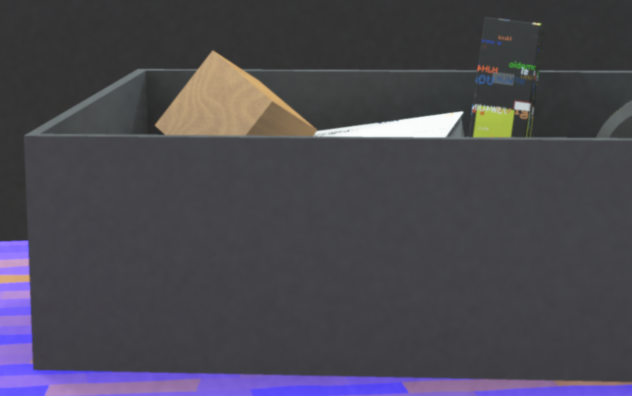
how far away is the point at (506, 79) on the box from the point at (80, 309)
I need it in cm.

Around 26.8 centimeters.

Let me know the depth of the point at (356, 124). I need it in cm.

Depth: 143.4 centimeters.

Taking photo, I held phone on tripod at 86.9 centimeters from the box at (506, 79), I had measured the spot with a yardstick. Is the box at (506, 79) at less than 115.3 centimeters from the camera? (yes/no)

yes

